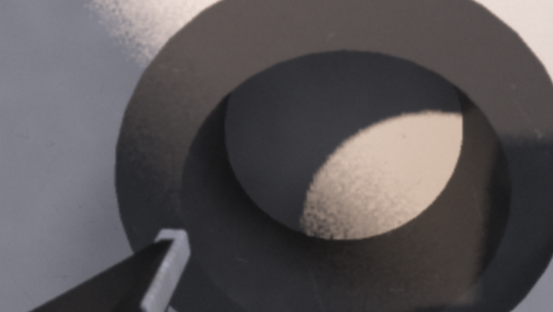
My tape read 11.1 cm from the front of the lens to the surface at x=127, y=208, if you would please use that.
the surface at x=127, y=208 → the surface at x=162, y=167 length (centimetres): 1.5
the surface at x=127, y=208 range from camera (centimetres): 11.1
